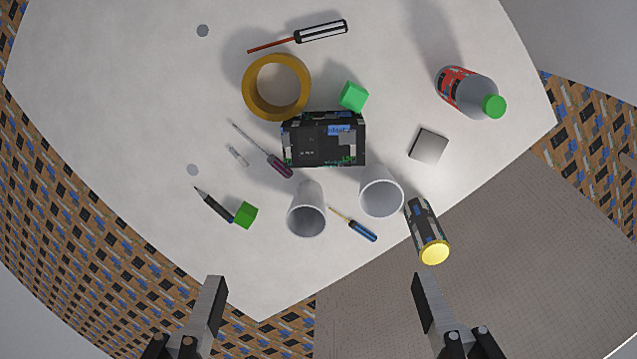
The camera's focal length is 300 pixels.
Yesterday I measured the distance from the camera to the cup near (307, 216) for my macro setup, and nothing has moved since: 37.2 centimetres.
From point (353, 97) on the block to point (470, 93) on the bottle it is 11.8 centimetres.
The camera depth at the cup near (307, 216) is 37.2 centimetres.
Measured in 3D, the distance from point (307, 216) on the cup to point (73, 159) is 40.2 centimetres.
